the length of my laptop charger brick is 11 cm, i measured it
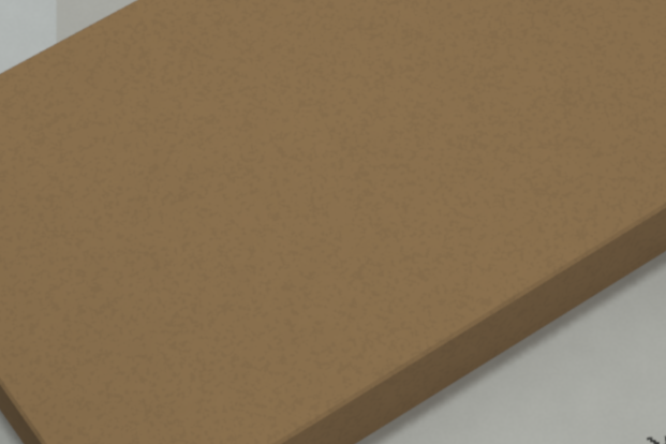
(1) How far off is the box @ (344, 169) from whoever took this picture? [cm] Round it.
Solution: 57
